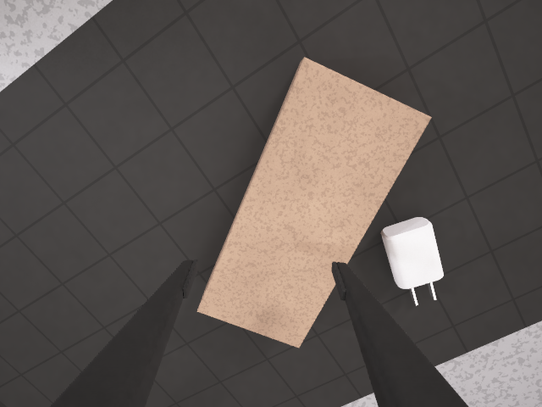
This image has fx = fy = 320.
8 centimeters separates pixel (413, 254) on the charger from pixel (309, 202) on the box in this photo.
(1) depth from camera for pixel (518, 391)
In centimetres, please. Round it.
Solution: Along the camera's viewing axis, pixel (518, 391) is 26 centimeters out.
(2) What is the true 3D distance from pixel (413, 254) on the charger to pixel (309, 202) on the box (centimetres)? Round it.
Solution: The straight-line distance between pixel (413, 254) on the charger and pixel (309, 202) on the box is 8 centimeters.
